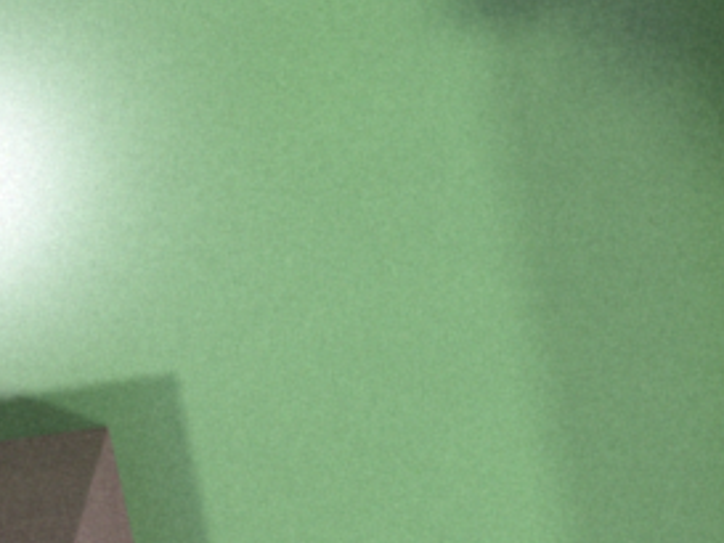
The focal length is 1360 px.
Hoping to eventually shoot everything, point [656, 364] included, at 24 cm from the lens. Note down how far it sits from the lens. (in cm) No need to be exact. I'd estimate 25 cm.
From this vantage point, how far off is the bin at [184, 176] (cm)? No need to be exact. I'd say 24 cm.
